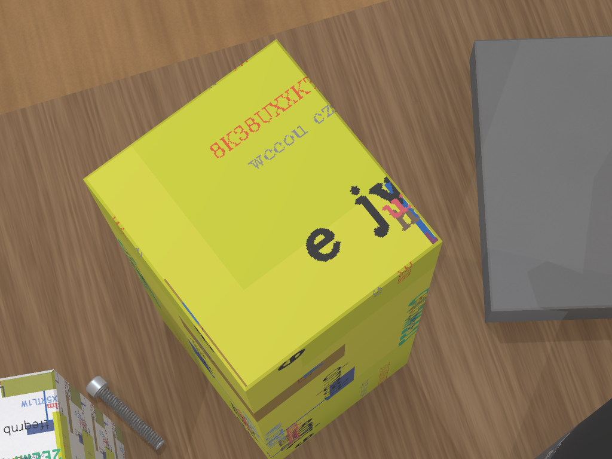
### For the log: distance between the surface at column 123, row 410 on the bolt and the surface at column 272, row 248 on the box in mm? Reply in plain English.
Roughly 205 mm in a straight line.

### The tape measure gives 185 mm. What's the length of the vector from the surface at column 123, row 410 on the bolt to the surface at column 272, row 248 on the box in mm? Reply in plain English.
Straight line: 185 mm.

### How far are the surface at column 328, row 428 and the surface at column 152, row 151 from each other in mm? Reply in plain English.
I get 191 mm.

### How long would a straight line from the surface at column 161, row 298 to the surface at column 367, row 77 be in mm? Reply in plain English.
168 mm

